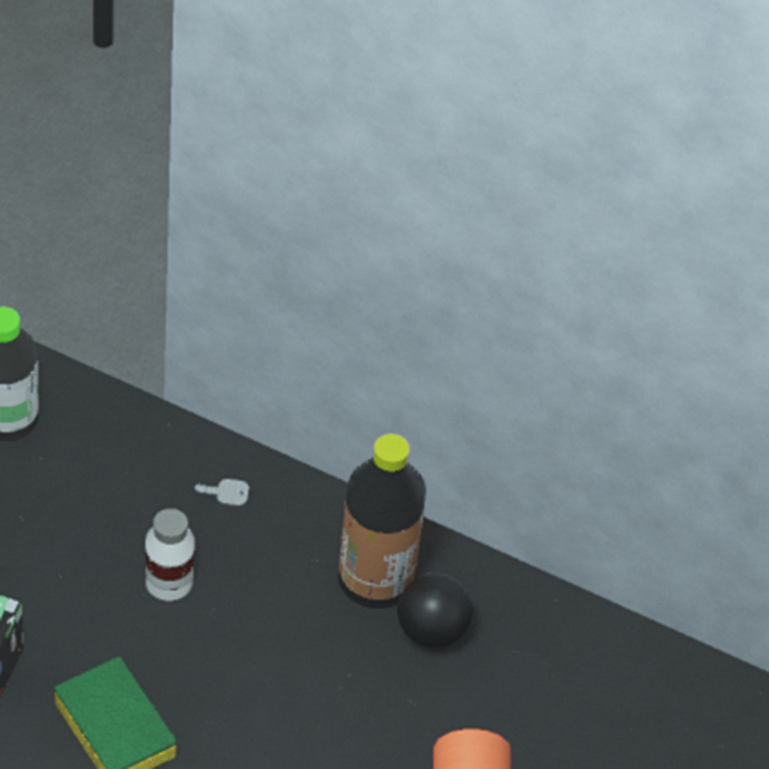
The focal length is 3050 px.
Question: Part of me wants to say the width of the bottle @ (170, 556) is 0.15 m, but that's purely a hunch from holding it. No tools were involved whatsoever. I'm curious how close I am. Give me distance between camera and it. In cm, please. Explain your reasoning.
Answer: Physical size: about 4.0 cm
Opposite edges: (146, 553), (192, 553)
Size in the image = 192 - 146 = 46 px
Distance from the camera = focal length * physical size / size in the image = 3050 * 4.0 / 46 = 265.2 cm
